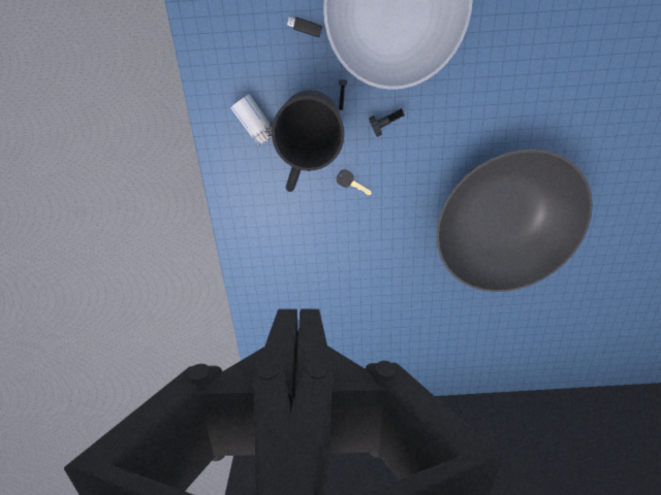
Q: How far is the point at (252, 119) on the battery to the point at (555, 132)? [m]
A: 0.359
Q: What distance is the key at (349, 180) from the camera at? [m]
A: 0.47
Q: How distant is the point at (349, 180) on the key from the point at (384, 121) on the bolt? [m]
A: 0.083
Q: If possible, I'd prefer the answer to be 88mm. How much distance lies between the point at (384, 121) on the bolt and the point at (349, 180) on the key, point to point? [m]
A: 0.083
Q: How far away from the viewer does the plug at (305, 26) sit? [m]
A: 0.394
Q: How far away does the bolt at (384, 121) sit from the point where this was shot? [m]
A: 0.427
